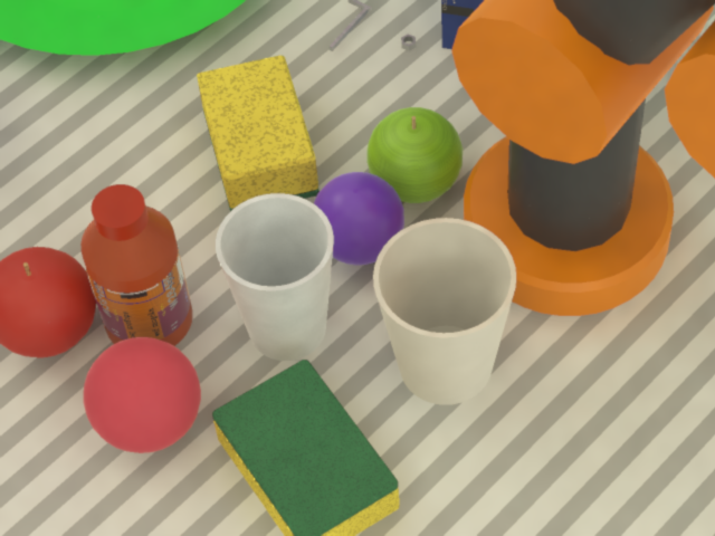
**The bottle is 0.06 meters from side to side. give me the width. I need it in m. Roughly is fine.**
0.06 meters.

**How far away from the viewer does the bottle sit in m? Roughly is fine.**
Approx. 1.18 meters.

